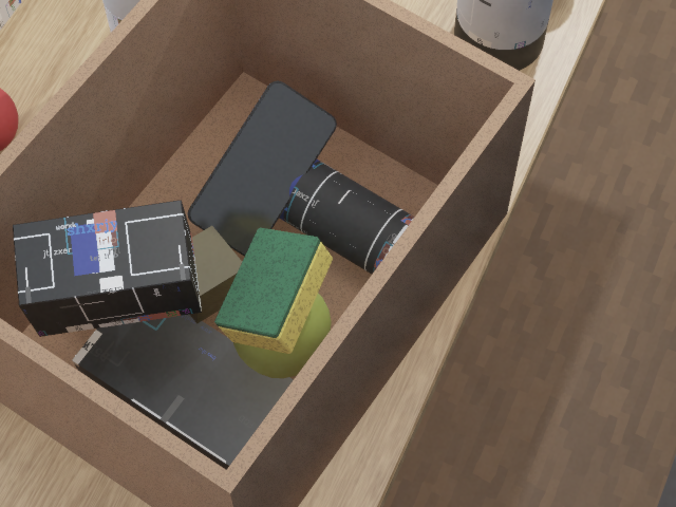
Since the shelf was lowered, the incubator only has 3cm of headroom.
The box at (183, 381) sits 120cm from the camera.
